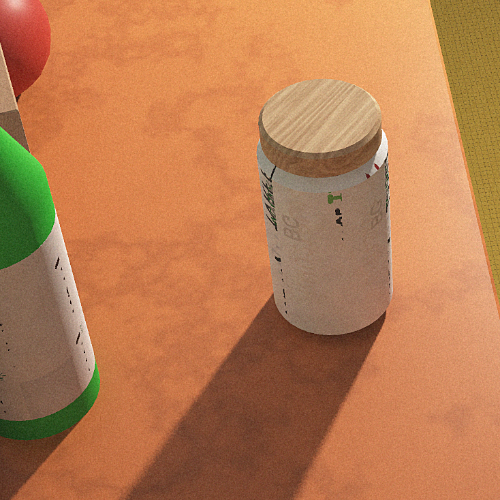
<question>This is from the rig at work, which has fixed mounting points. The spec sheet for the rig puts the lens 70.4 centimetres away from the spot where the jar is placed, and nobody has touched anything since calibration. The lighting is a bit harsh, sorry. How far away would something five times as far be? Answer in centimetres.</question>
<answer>That would be 352 centimetres.</answer>
